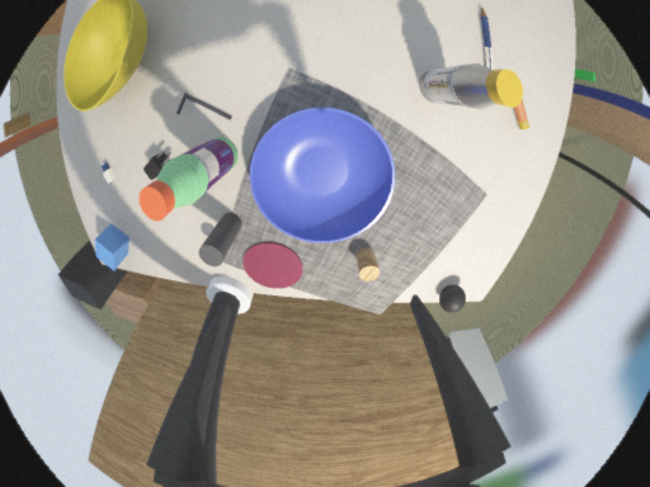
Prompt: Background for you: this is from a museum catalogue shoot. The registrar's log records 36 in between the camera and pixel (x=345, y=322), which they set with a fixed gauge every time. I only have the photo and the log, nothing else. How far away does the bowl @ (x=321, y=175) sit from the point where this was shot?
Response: roughly 14.1 in

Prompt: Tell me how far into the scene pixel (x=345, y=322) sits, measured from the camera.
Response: 36 in

